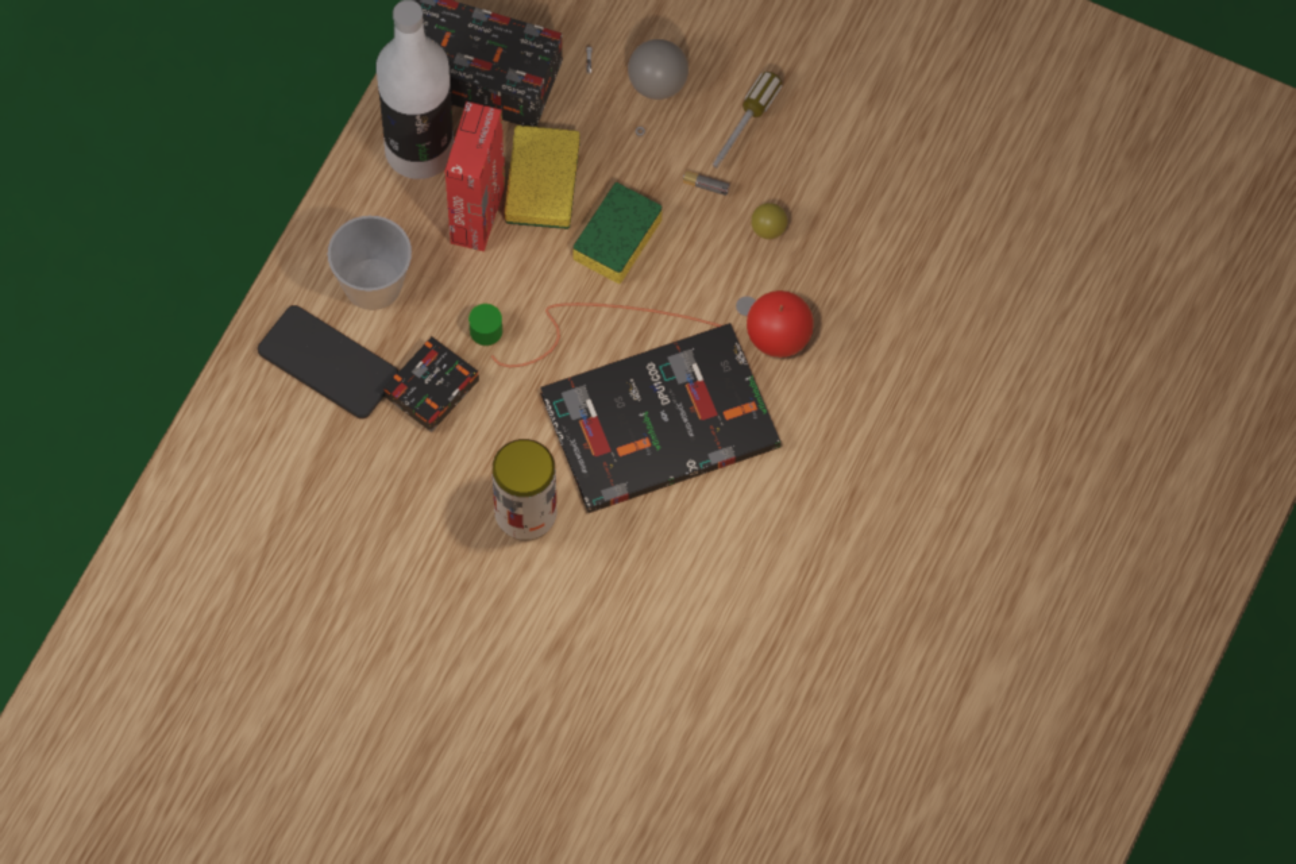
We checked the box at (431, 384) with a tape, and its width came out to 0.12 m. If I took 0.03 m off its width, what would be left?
0.09 m
